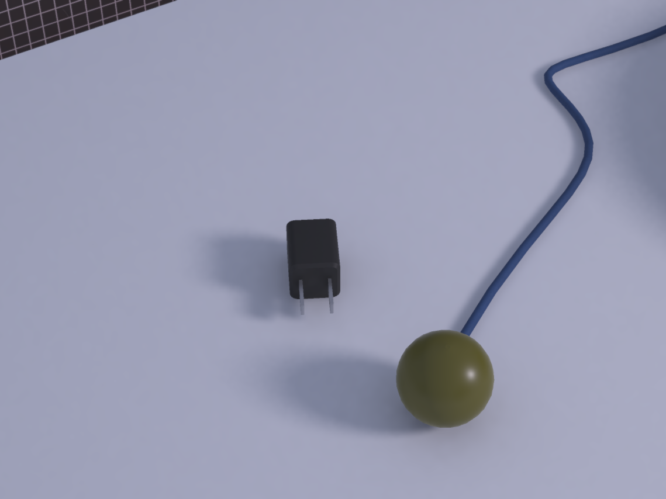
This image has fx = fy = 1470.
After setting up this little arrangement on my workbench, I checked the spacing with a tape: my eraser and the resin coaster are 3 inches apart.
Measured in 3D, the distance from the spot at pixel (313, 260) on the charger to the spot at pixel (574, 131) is 7 inches.
